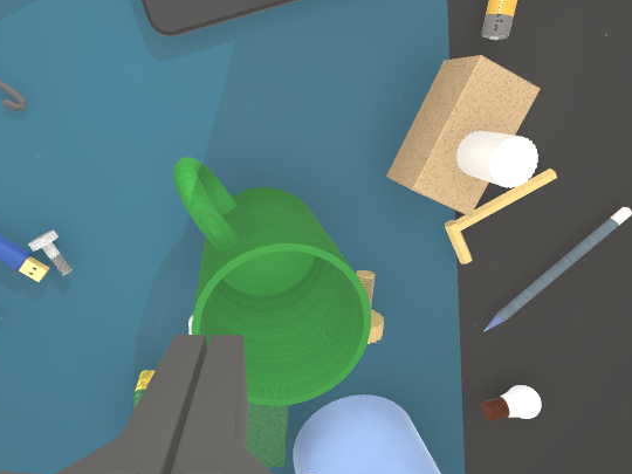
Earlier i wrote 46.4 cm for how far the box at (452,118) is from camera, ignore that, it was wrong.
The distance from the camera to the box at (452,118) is 22.3 cm.
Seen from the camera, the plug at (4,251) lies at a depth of 23 cm.
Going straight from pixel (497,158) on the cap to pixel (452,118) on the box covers 3.5 cm.
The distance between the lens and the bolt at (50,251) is 23.5 cm.
